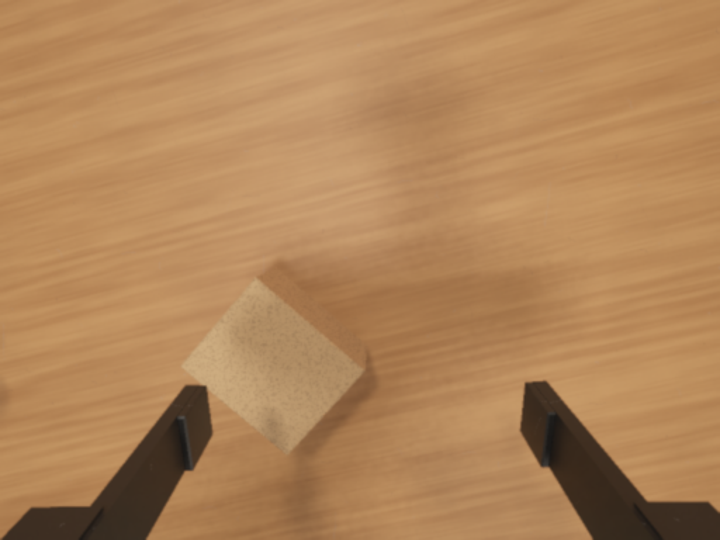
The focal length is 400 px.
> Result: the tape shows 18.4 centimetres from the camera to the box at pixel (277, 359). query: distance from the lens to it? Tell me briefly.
Depth: 18.4 centimetres.
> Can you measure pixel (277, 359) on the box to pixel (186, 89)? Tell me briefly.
14.8 centimetres
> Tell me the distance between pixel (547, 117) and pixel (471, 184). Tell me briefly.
5 centimetres
